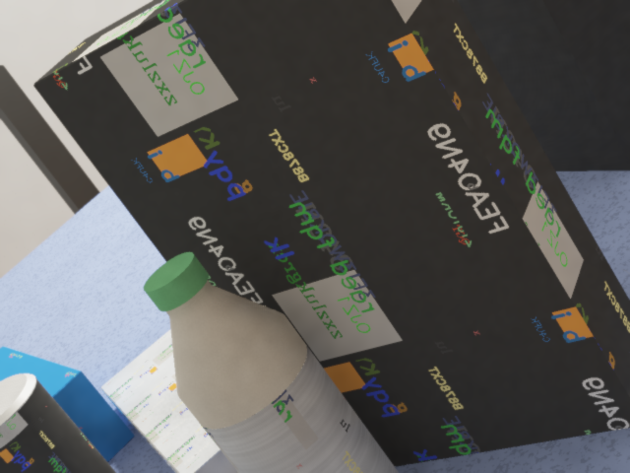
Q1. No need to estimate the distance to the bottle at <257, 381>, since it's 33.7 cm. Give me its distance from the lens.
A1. 33.7 cm

